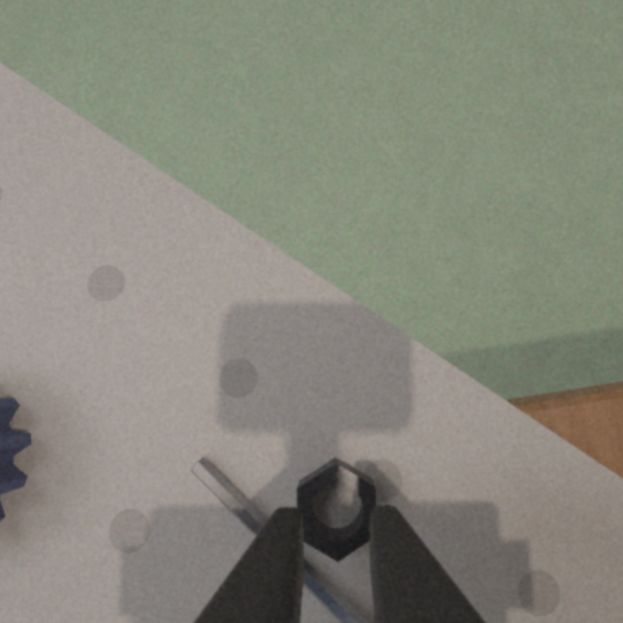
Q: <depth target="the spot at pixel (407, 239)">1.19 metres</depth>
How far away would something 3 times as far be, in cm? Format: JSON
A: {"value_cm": 357}
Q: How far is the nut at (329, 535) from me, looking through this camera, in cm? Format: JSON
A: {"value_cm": 15.3}
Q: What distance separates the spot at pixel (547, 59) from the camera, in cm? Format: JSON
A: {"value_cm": 125.2}
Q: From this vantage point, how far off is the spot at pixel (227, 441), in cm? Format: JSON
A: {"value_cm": 16.9}
